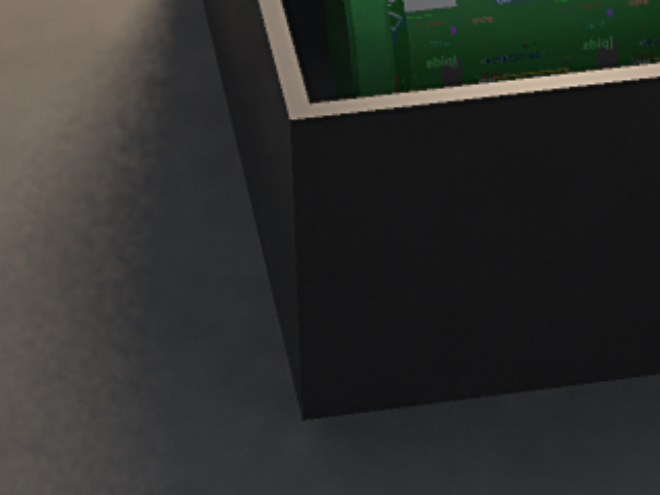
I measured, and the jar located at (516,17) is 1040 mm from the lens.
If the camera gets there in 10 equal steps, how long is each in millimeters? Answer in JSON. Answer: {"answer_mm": 104}
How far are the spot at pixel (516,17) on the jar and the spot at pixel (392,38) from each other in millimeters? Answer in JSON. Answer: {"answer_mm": 44}
